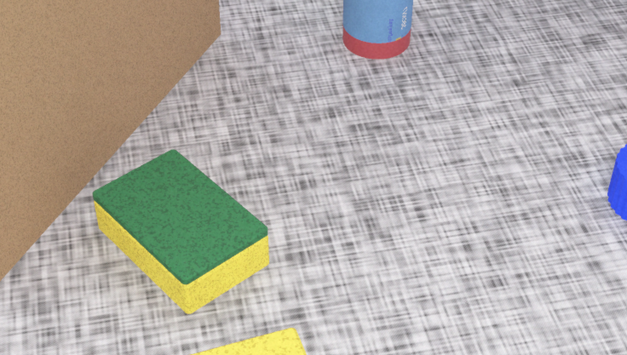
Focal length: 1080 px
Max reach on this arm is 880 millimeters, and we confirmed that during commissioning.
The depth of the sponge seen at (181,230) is 642 millimeters.
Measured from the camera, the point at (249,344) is 583 millimeters away.
